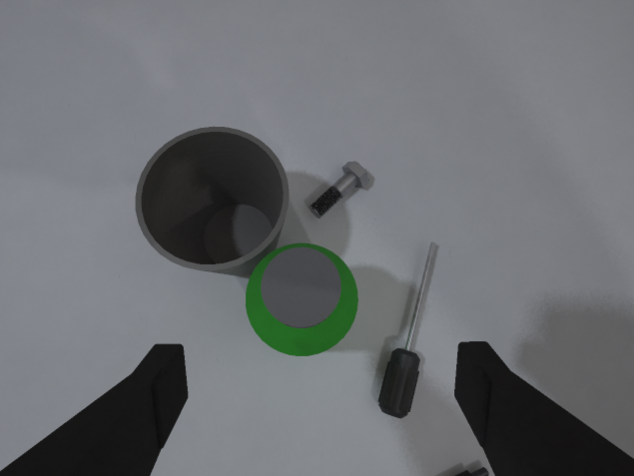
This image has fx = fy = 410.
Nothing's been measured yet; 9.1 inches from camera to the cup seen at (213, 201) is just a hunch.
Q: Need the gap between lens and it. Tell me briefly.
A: 11 inches or so.
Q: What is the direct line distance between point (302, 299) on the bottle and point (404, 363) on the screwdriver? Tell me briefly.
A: I get 5.2 inches.
